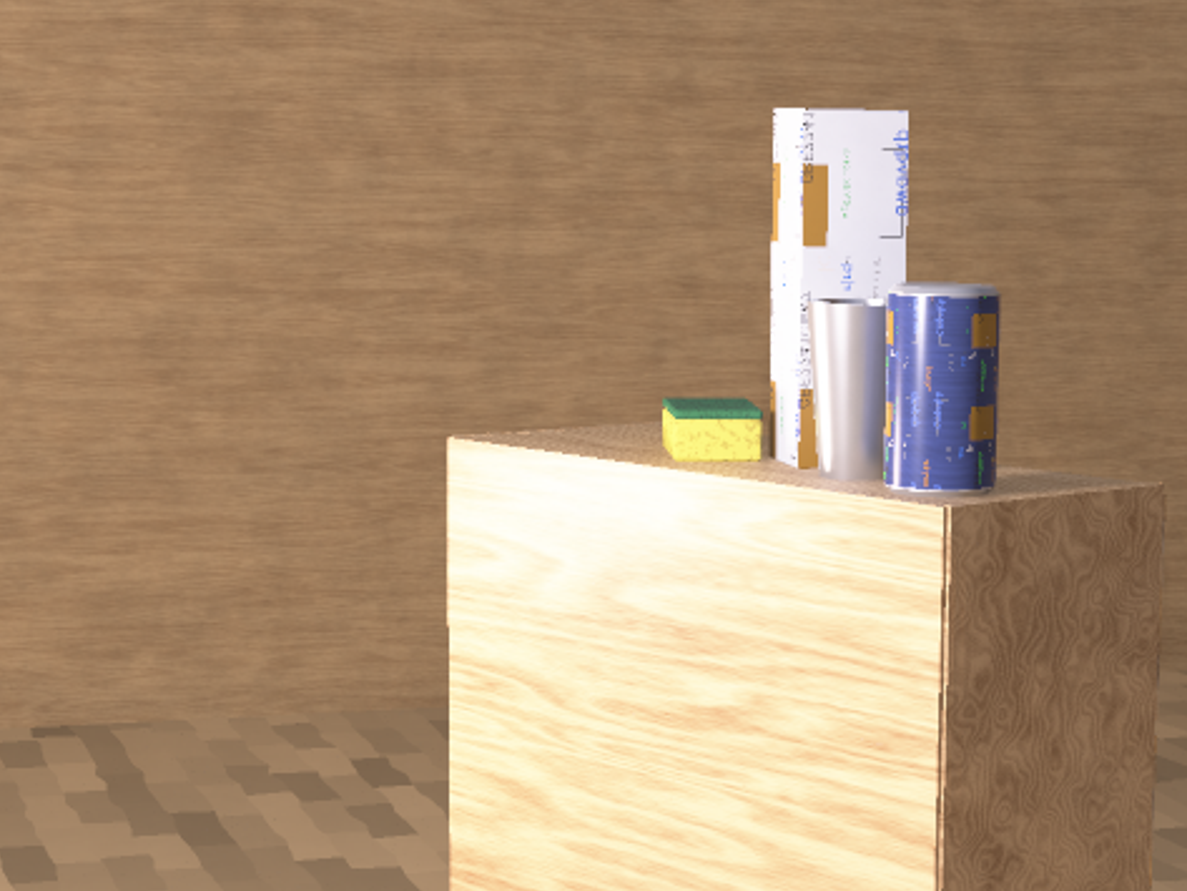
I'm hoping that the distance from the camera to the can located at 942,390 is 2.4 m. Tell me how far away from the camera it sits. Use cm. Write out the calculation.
True size ≈ 6.4 cm
Edges: (886, 389), (996, 391)
Apparent size = √((996 - 886)² + (391 - 389)²) = 110 px
Focal length ≈ 3030 px
Distance = focal length · true size / apparent size = 3030 · 6.4 / 110 = 176.3 cm
